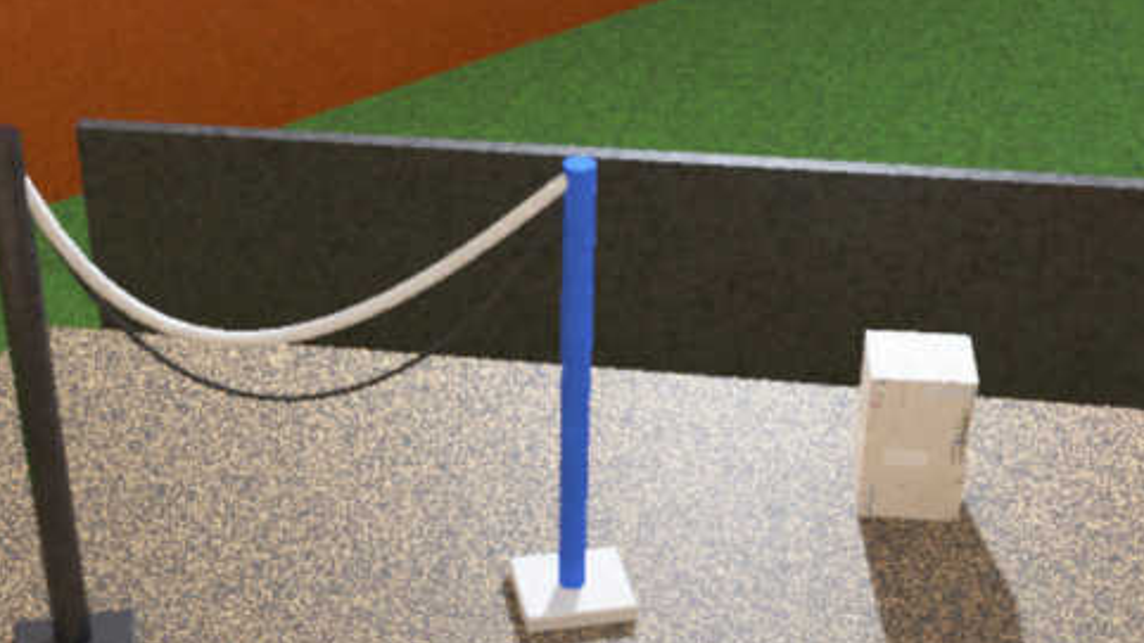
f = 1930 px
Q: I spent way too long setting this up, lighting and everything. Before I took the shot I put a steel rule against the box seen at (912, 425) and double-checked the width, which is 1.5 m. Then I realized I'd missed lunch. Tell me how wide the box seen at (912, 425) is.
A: About 0.08 m, going by the photo. Is 1.5 m a typo?
